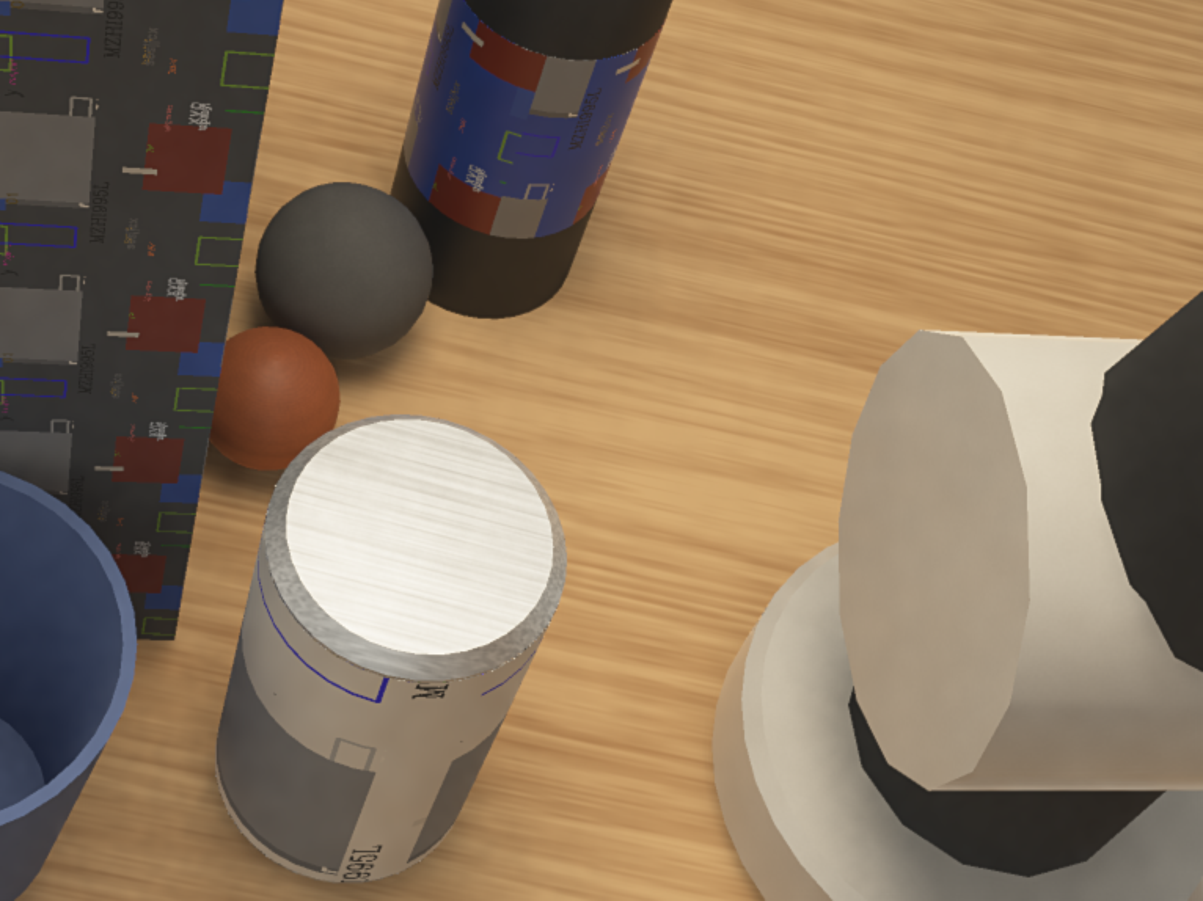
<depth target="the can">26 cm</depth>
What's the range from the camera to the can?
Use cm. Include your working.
Distance from the camera = 26.0 cm (your figure)
So the depth is 26.0 cm.
